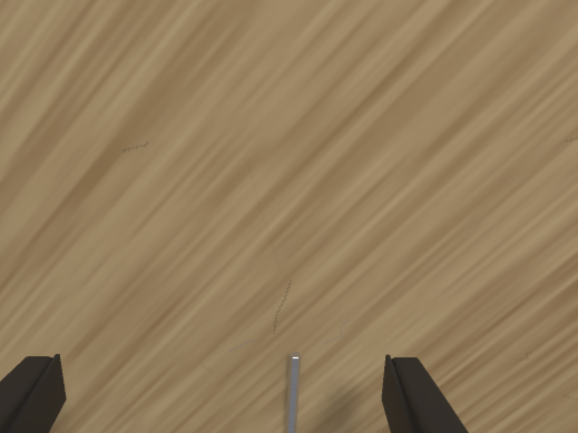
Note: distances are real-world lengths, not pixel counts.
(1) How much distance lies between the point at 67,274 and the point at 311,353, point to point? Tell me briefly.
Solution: Approximately 70 millimeters.
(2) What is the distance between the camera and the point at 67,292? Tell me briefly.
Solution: Approximately 142 millimeters.
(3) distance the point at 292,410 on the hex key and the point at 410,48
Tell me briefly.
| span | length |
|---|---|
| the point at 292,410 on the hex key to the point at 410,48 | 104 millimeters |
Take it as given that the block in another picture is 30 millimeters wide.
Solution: That's given as 104 millimeters.
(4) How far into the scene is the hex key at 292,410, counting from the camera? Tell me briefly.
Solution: 154 millimeters.
